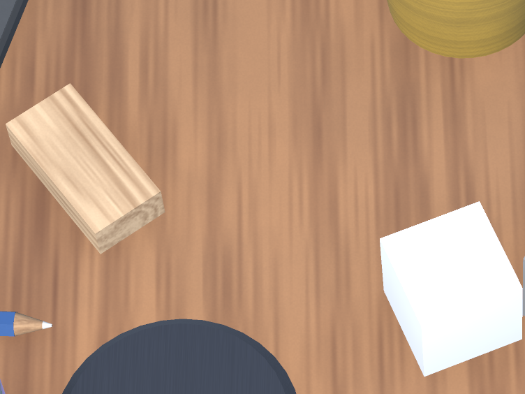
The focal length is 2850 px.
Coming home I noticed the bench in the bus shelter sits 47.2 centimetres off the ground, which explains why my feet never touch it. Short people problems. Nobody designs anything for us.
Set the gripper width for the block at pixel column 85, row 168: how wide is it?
approx. 3.1 centimetres
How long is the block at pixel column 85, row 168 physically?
approx. 6.2 centimetres
